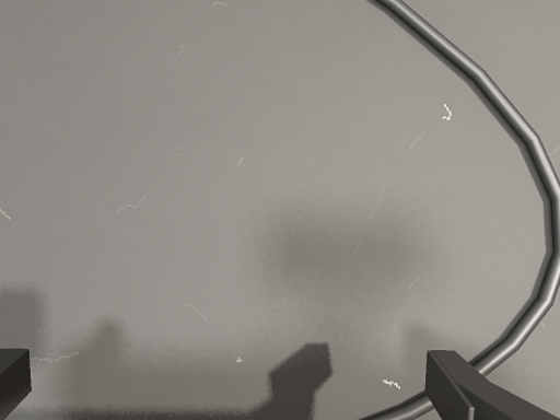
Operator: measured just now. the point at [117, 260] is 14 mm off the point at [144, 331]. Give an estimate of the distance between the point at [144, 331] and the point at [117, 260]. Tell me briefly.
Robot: Measured point to point, the point at [144, 331] and the point at [117, 260] are 14 mm apart.
